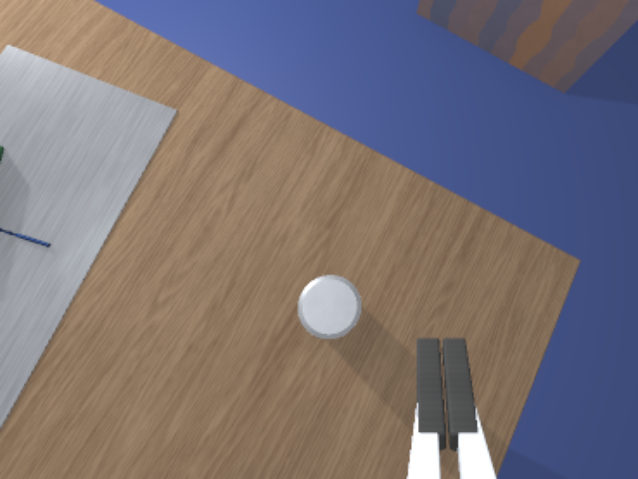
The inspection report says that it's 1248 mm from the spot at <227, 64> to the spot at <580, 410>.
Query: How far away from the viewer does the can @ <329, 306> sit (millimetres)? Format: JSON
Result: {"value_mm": 338}
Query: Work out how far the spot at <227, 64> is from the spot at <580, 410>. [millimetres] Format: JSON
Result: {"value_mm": 1248}
